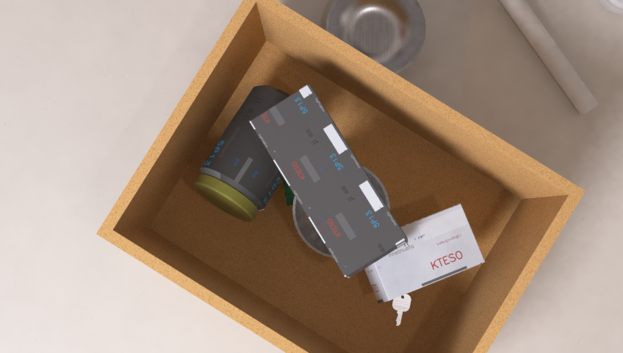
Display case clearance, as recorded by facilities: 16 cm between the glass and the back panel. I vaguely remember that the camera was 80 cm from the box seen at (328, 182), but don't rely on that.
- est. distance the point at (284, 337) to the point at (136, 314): 29 cm
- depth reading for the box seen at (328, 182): 99 cm
